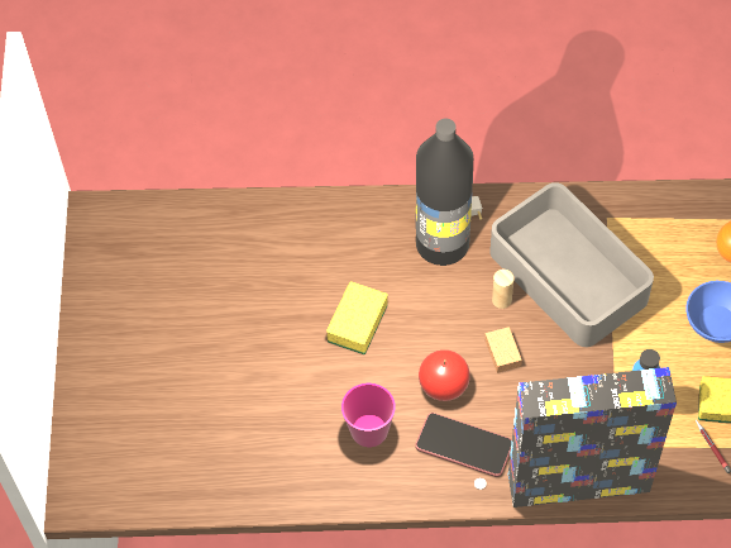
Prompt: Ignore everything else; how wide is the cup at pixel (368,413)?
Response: 0.08 m.

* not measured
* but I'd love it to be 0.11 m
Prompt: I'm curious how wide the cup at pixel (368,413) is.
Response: 0.08 m.

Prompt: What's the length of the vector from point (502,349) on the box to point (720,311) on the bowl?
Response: 0.36 m.

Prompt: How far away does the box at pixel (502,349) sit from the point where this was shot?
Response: 2.66 m.

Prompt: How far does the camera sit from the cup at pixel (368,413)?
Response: 2.62 m.

